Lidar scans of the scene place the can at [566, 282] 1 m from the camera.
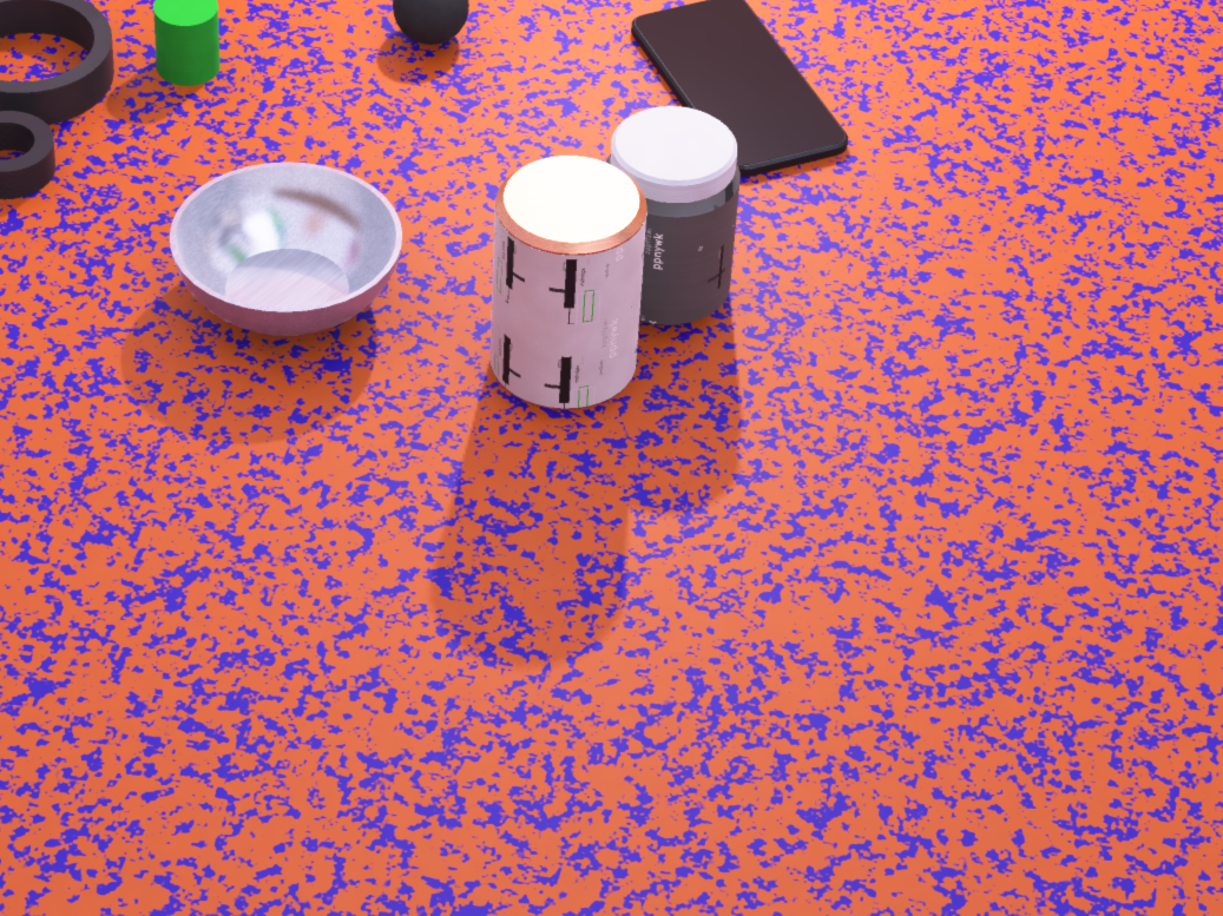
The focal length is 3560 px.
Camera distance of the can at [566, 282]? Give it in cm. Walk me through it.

Distance = 100.0 cm (as stated)
There's nothing to calculate: the depth is 100.0 cm.
